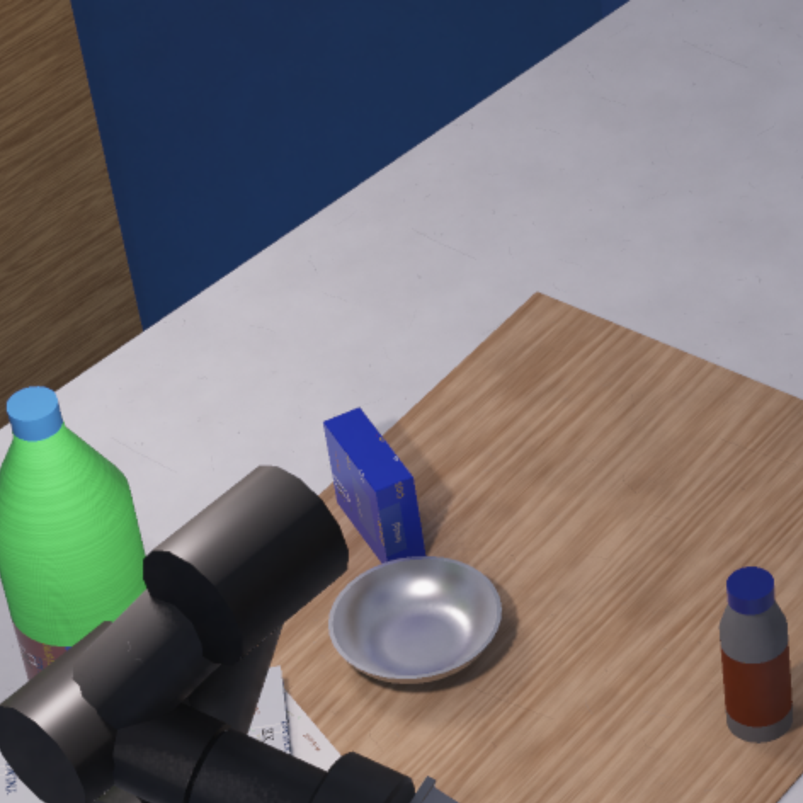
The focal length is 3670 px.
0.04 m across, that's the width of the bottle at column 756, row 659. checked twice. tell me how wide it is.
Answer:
0.04 m
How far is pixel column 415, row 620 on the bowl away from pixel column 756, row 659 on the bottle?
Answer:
0.26 m
